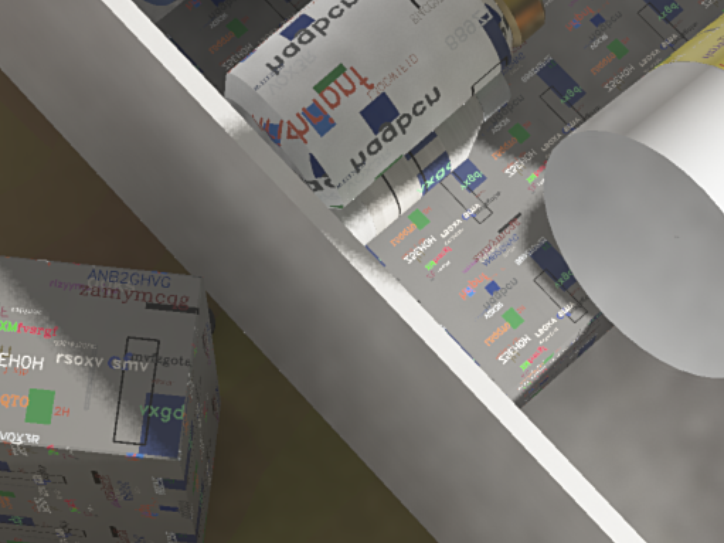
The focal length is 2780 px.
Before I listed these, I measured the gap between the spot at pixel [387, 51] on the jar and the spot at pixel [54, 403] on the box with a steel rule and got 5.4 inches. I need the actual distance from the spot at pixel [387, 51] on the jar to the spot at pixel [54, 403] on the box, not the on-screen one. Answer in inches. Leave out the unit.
5.4
